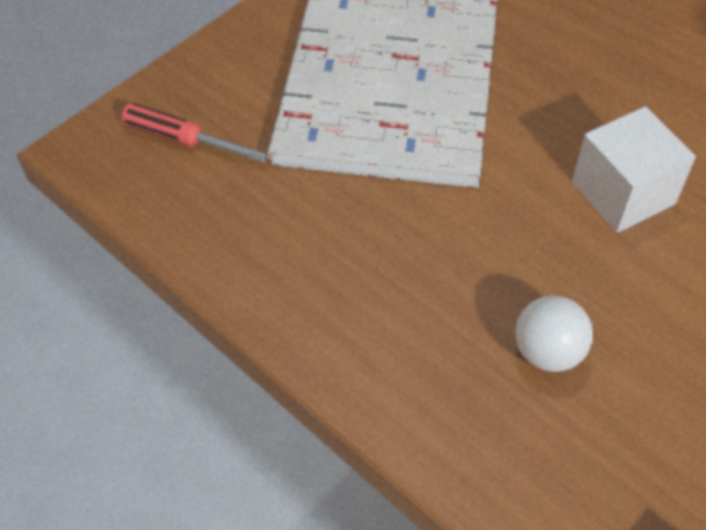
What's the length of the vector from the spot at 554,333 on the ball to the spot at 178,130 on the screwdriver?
268 mm
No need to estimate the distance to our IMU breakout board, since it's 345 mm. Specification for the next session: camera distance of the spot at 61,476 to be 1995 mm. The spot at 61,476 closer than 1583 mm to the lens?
Yes
